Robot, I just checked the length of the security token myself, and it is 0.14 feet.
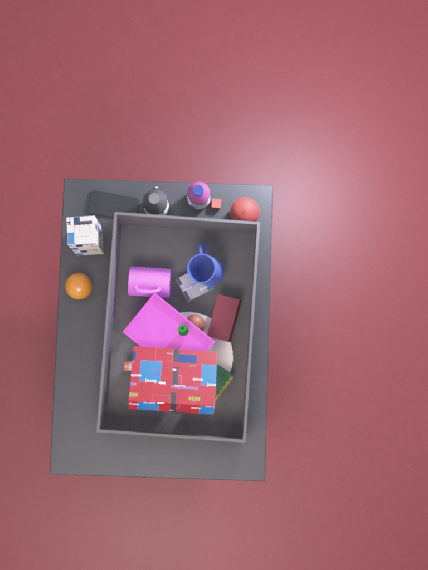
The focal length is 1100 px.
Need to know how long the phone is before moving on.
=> That's around 0.5 feet.
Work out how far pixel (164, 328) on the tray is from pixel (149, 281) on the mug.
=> Straight line: 0.5 feet.
